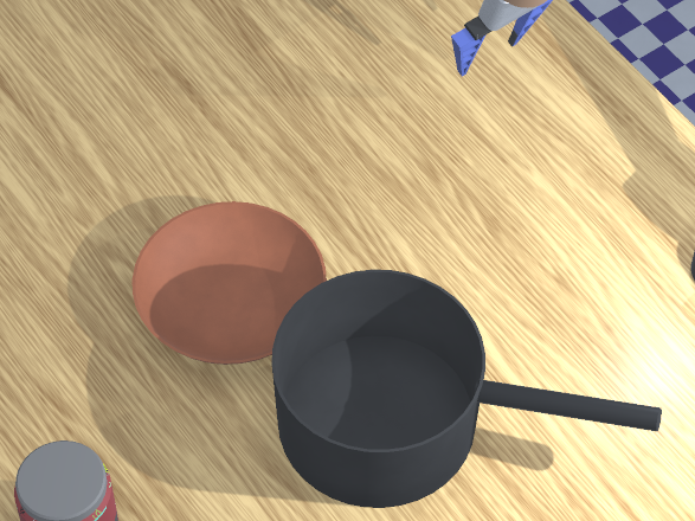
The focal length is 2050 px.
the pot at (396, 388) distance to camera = 202 cm
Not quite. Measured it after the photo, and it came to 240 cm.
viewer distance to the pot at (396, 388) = 240 cm
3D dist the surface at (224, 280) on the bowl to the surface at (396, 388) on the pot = 26 cm
